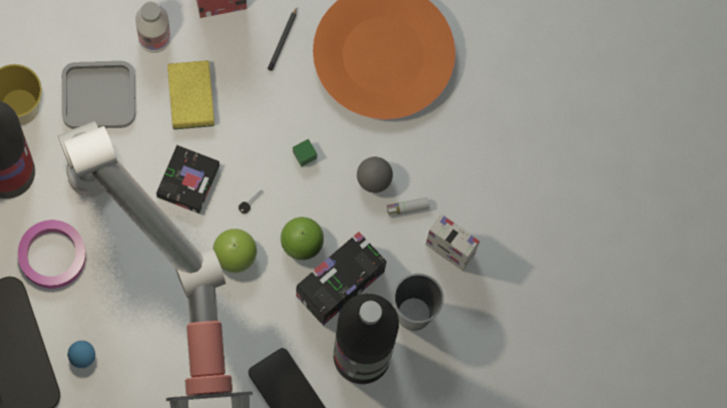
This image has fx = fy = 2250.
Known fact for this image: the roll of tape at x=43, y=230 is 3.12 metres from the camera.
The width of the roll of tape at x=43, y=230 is 0.09 metres.
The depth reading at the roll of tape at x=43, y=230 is 3.12 metres.
